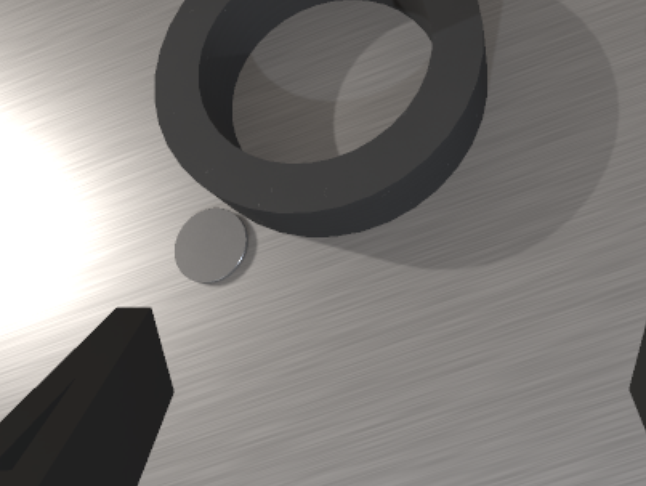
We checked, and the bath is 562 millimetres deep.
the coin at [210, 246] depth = 202 millimetres.
